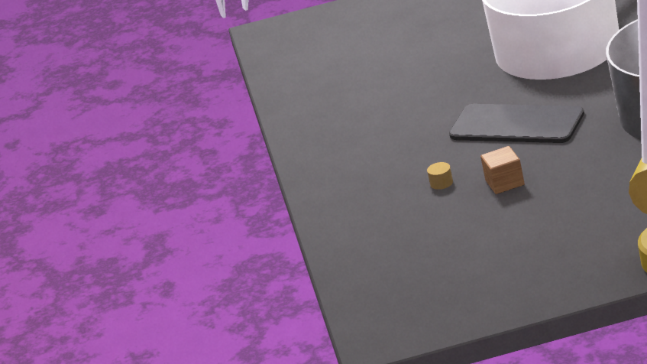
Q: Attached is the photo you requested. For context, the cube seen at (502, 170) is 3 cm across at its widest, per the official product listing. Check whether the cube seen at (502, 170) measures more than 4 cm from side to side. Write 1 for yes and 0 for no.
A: 0
